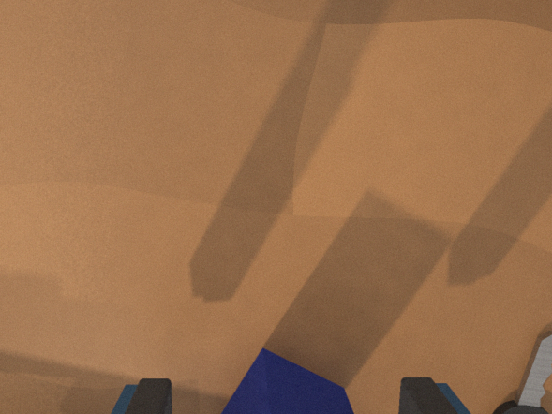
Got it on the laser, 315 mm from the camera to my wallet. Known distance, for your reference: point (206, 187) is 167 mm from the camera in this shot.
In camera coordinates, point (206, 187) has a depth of 167 mm.
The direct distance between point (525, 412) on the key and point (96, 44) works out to 243 mm.
